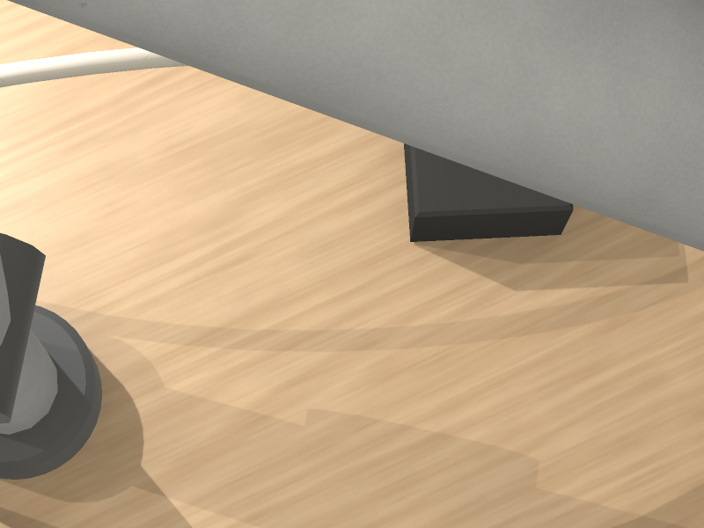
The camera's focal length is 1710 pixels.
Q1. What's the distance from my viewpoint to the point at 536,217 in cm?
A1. The depth is 83.8 cm.

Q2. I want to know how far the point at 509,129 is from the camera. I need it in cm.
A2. About 31.5 cm.

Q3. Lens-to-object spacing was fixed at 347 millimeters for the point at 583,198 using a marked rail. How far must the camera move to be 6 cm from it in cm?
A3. That comes to 28.7 cm.

